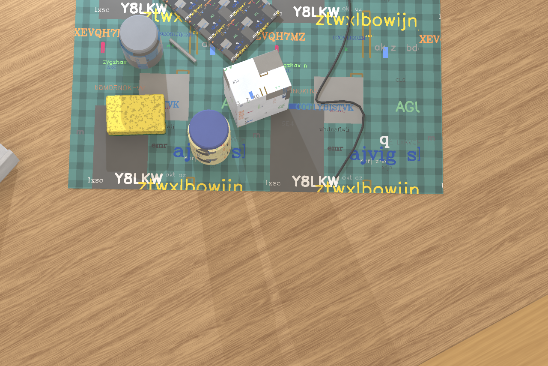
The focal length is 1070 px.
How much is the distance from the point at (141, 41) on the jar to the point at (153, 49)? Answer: roughly 0.03 metres
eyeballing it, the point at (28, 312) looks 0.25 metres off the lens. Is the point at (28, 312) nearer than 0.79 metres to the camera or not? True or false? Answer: false
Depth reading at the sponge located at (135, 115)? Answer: roughly 1.83 metres
